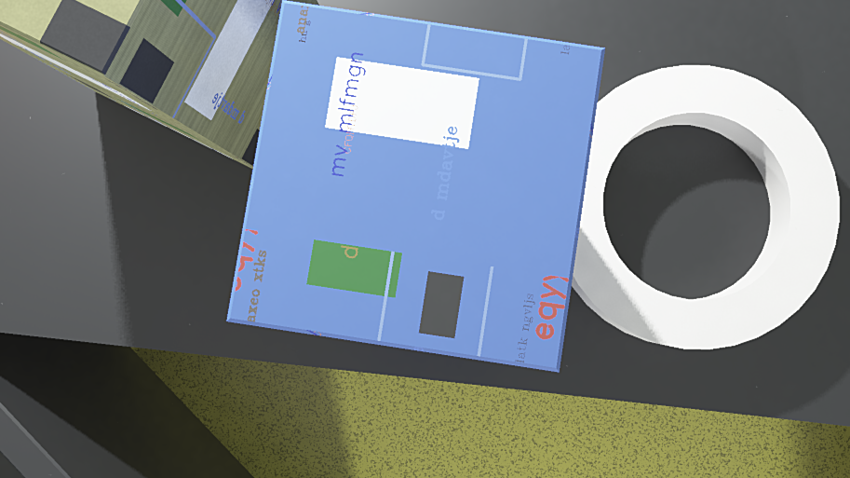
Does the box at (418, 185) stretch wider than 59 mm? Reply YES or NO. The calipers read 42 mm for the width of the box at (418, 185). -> NO
